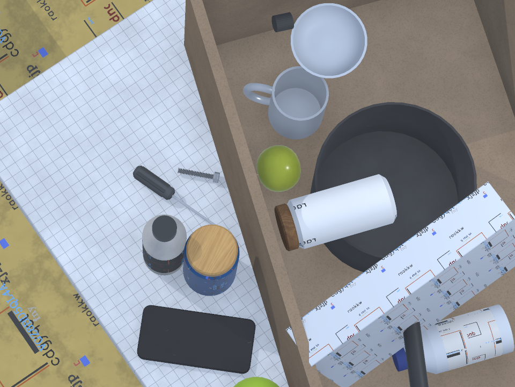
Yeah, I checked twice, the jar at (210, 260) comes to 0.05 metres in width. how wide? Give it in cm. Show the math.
Physical size ≈ 5.0 cm (your figure)
Answer: 5.0 cm
